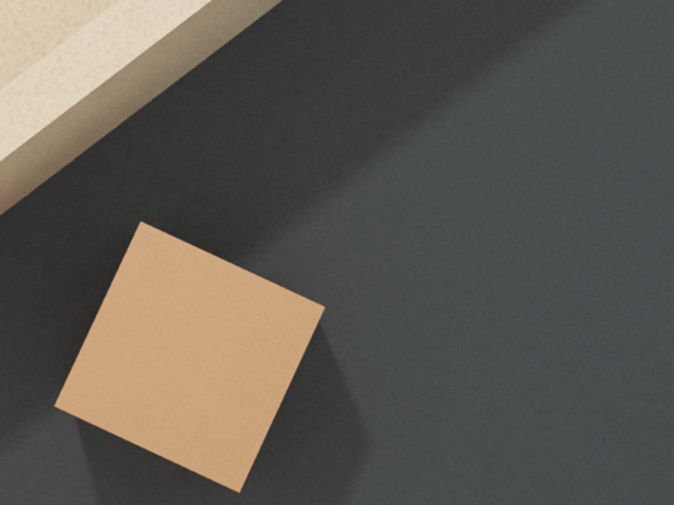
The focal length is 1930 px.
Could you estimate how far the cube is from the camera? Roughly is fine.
around 47 cm
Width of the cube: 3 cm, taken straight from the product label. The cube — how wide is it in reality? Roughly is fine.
3 cm
